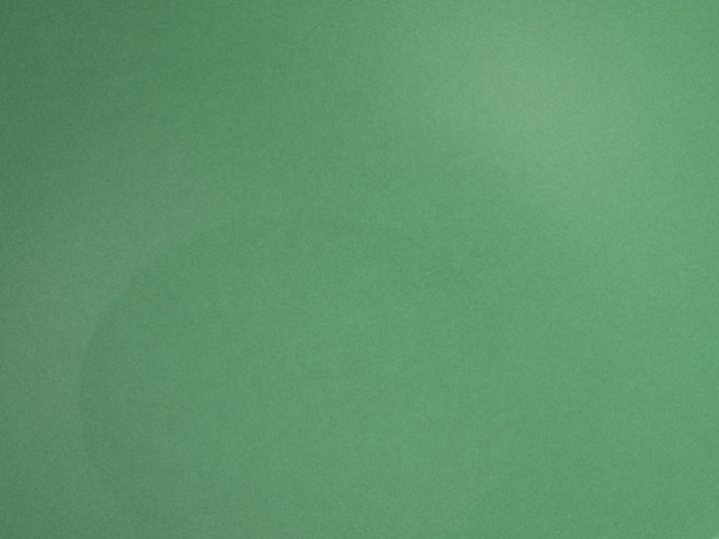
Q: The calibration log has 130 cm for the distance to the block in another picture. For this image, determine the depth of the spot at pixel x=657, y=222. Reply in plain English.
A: Close to 77 cm.
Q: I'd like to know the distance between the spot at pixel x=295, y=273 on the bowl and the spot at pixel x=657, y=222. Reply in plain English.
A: It comes to 7 cm.
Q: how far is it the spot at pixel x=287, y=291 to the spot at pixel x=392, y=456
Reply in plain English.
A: About 4 cm.
